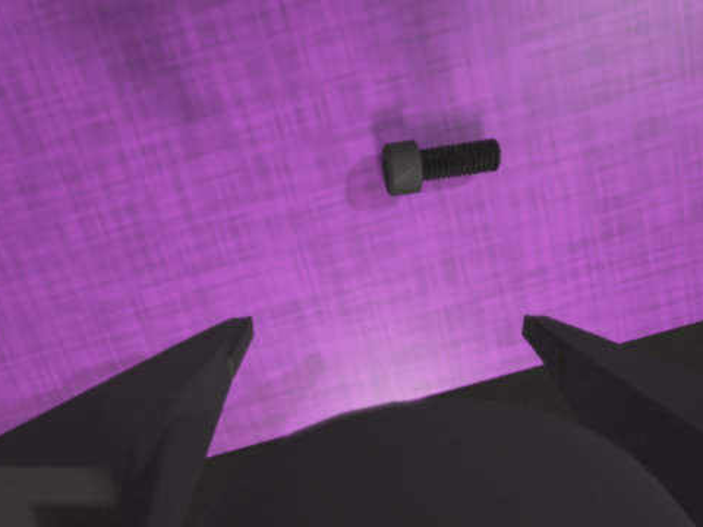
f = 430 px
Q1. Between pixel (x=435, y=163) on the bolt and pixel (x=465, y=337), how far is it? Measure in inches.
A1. 3.8

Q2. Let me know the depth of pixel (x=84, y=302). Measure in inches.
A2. 8.6

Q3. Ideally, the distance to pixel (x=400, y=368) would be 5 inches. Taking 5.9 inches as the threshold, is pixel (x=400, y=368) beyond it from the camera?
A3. Yes.

